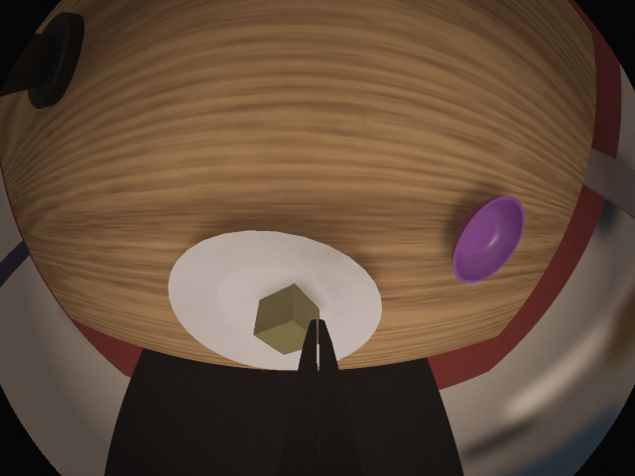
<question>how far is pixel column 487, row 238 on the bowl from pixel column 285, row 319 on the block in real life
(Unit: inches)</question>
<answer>7.1 inches</answer>
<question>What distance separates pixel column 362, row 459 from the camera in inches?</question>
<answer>Roughly 11.8 inches.</answer>
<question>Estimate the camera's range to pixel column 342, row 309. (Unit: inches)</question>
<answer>The depth is 6.9 inches.</answer>
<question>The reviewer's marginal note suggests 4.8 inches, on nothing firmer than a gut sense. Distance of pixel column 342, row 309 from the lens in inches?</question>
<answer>Around 6.9 inches.</answer>
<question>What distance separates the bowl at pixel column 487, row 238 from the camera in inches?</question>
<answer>Roughly 5.9 inches.</answer>
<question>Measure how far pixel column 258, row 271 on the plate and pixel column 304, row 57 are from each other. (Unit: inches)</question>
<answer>About 5.6 inches, straight-line.</answer>
